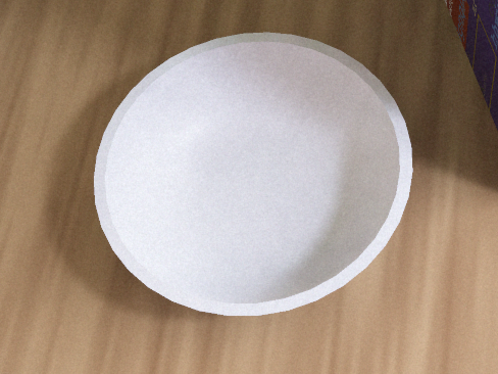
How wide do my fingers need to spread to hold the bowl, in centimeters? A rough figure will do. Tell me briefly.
The span of the bowl from edge to edge is 8 cm.
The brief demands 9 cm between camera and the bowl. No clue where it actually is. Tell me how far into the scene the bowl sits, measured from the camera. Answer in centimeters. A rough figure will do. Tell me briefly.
Relative to the camera, the bowl sits at a depth of 27 cm.
